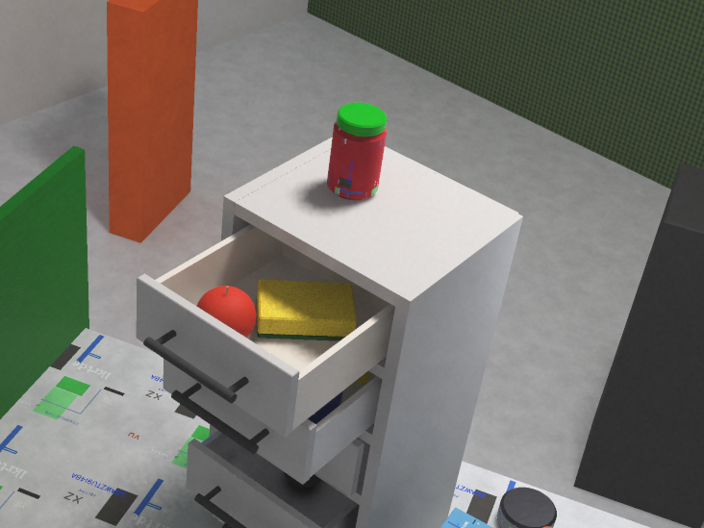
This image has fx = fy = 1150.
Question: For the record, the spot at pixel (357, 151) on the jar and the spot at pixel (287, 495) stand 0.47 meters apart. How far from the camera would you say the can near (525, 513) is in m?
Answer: about 1.58 meters

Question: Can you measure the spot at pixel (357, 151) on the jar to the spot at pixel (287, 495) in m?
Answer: 0.47 meters

